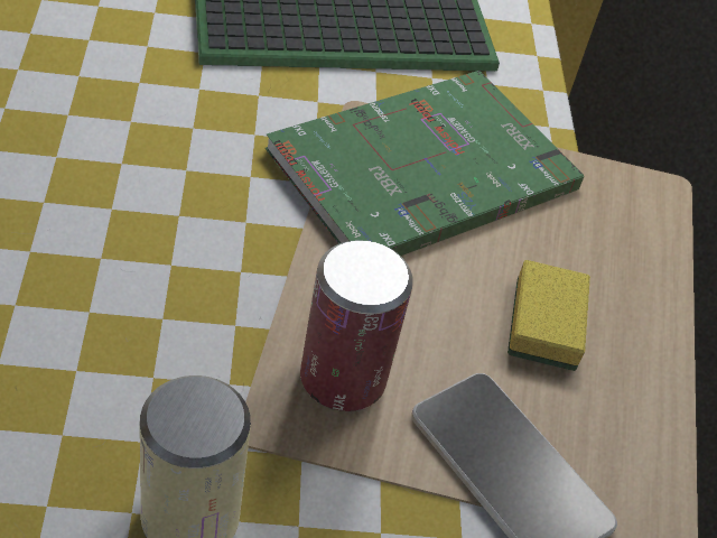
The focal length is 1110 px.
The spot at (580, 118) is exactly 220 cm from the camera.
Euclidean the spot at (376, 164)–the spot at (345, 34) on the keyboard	19.1 cm
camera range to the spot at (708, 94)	158.5 cm
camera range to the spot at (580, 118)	220 cm
